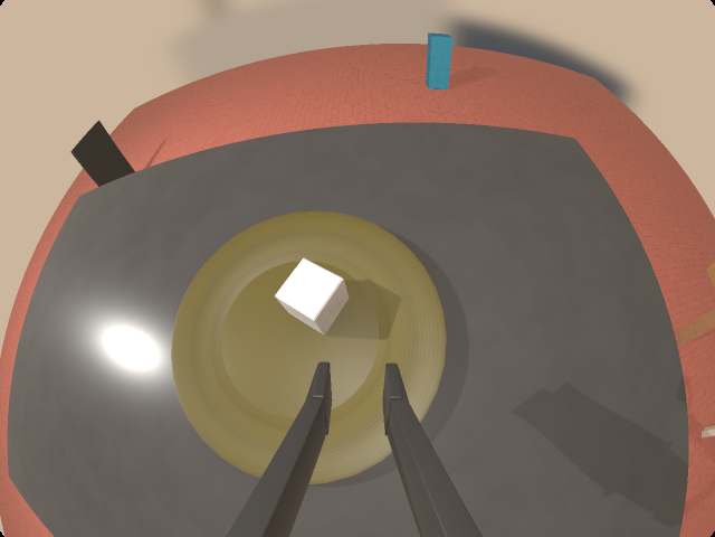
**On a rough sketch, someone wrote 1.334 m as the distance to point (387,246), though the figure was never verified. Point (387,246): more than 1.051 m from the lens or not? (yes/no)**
No.

